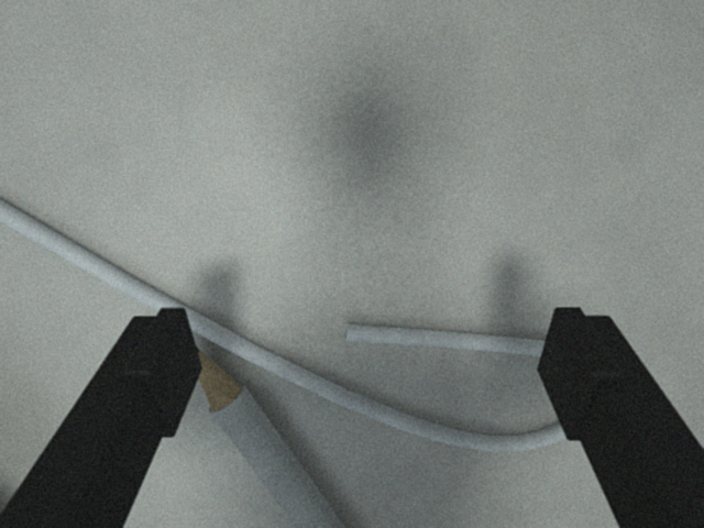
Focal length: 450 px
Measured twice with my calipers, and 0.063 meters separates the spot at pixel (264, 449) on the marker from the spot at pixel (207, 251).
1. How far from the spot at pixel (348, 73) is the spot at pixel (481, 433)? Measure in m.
0.127 meters
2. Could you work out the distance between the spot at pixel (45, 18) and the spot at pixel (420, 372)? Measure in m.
0.148 meters
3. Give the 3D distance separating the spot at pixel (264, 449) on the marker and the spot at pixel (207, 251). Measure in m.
0.063 meters
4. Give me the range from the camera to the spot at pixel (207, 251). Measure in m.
0.135 meters
